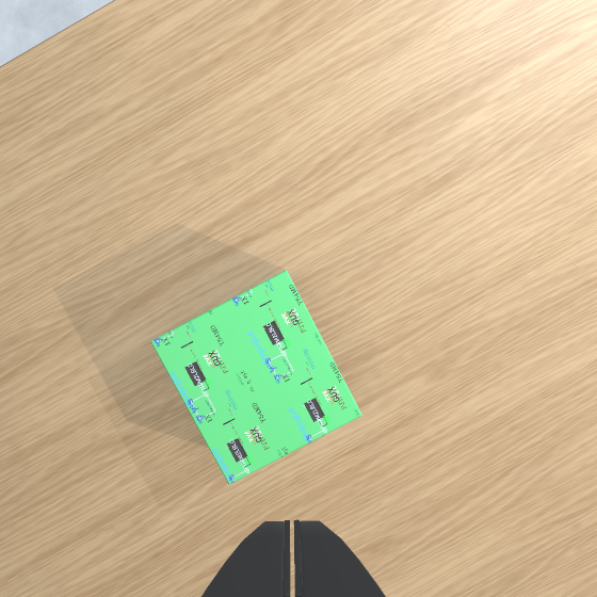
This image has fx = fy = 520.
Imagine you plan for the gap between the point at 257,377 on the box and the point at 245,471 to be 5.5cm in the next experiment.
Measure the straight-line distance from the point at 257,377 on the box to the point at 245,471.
6.1cm
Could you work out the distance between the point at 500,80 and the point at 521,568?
35.9cm
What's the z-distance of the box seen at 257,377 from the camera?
32.5cm
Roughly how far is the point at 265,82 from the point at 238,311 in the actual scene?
16.6cm
